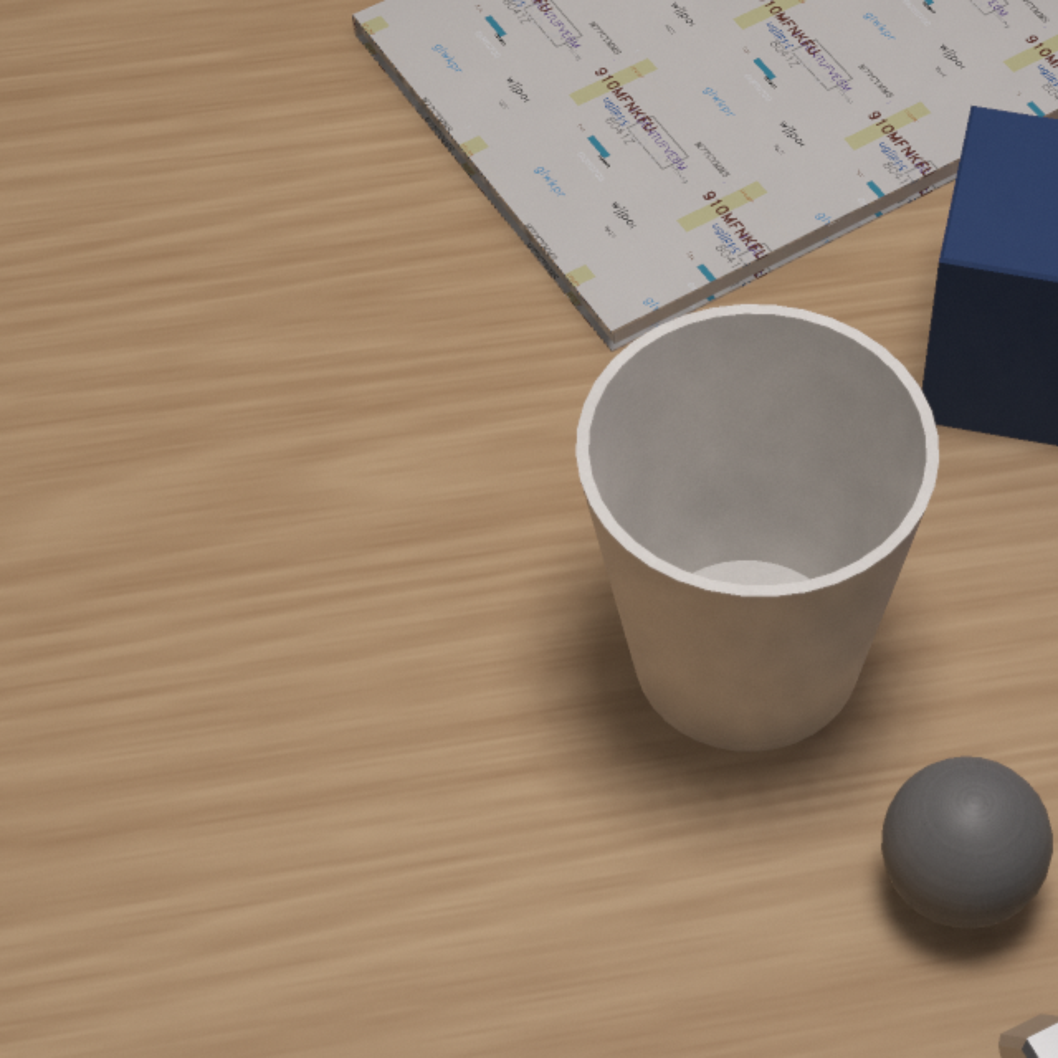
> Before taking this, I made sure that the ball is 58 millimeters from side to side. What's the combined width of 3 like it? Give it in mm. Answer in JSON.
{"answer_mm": 174}
